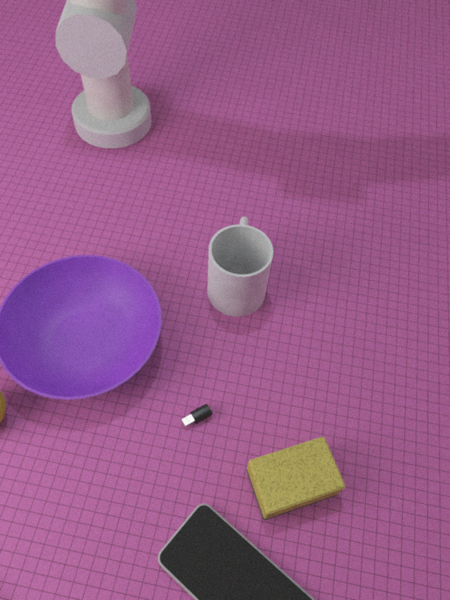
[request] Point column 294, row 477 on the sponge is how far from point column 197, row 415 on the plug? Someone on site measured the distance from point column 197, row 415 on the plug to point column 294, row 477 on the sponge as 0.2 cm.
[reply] It looks closer to 12.6 cm, so I'd double-check that 0.2 cm.
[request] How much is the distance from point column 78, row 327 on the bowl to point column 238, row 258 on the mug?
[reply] Approximately 22 cm
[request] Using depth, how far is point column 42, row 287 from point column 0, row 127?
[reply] Approximately 33.9 cm
